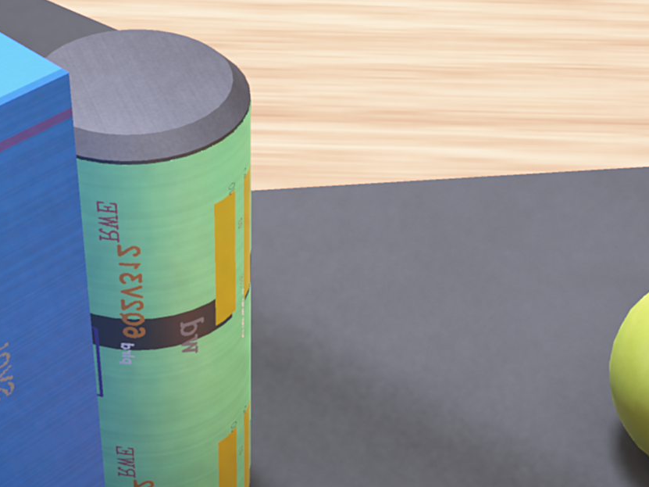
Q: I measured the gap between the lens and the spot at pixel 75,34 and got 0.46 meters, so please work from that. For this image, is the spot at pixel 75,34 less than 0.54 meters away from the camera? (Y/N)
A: Y
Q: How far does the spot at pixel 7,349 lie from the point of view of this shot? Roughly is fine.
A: Approx. 0.2 meters
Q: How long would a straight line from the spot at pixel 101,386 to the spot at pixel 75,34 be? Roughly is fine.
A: Approx. 0.21 meters
